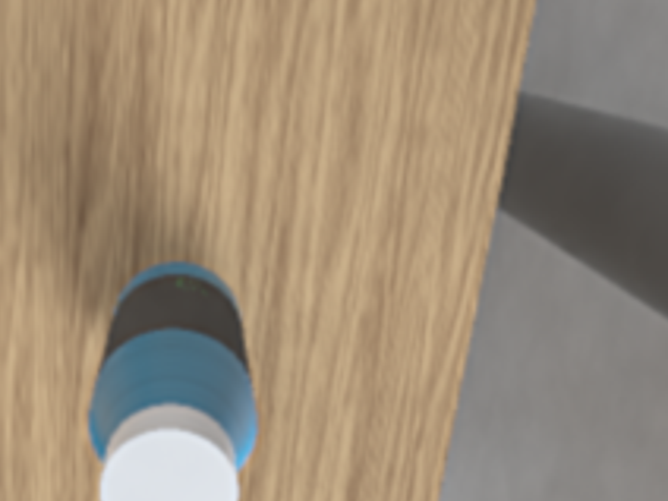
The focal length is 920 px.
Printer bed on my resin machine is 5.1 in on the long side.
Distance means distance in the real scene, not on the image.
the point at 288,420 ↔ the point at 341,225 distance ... 2.8 in
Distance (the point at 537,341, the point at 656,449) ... 11.2 in
